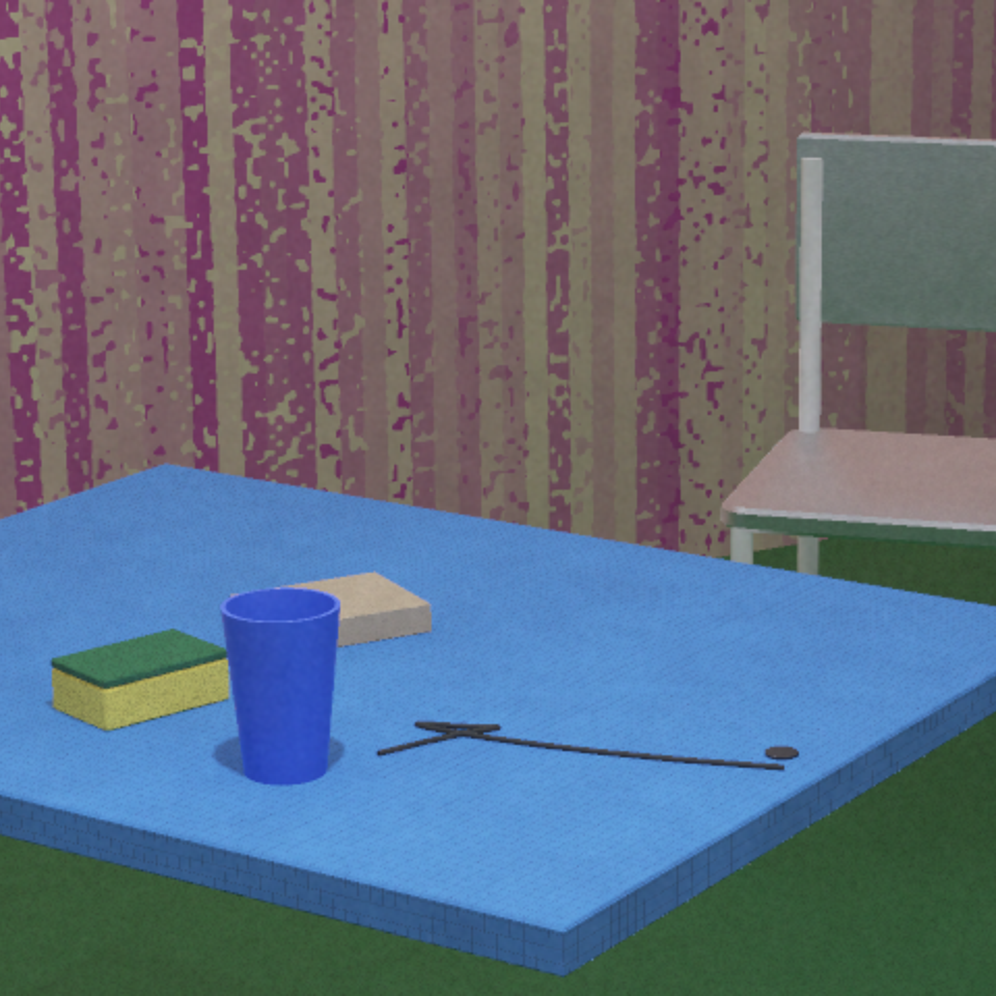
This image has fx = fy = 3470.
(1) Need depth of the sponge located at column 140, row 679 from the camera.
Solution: 7.4 ft
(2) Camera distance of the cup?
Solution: 6.9 ft
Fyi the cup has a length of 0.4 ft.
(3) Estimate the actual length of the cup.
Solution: 0.4 ft
